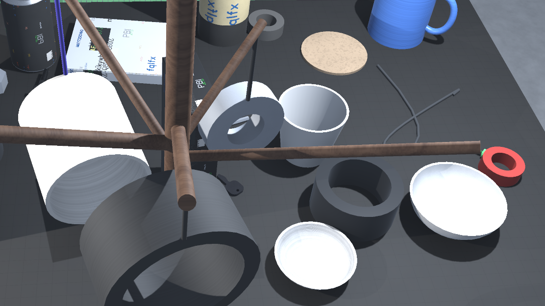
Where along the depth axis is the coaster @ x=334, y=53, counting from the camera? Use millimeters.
1100 millimetres.
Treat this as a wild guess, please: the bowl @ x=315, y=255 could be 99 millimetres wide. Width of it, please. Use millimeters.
93 millimetres.
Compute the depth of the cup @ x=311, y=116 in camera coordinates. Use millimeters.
963 millimetres.
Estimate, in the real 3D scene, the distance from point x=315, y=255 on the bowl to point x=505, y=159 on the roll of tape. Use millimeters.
314 millimetres.
